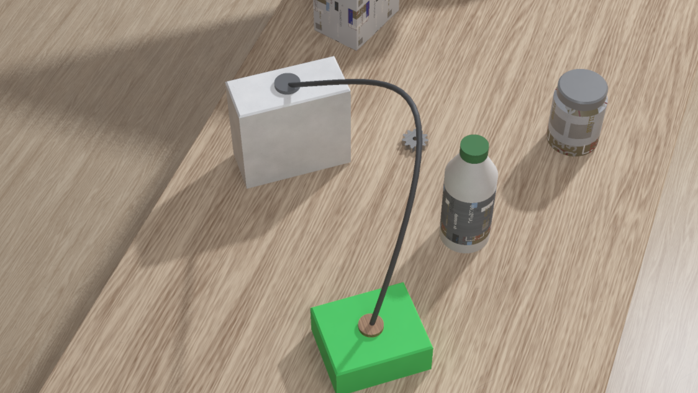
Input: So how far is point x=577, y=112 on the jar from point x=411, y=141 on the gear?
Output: Around 0.7 feet
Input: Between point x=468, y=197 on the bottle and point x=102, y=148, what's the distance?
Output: Around 3.9 feet
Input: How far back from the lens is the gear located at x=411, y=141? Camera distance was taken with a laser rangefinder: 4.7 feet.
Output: 4.7 feet
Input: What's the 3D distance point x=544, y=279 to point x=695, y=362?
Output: Around 2.5 feet
